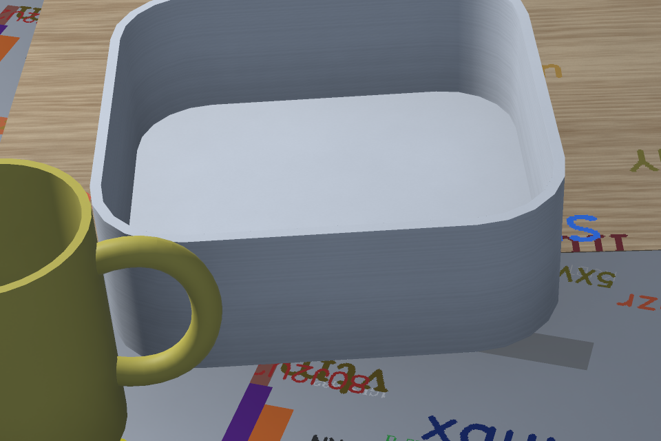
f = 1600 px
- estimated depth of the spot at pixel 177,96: 67.8cm.
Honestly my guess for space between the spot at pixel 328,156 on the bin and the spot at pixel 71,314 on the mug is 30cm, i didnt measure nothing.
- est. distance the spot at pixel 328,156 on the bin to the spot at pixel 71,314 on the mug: 19cm.
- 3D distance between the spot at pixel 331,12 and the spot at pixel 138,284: 17.1cm.
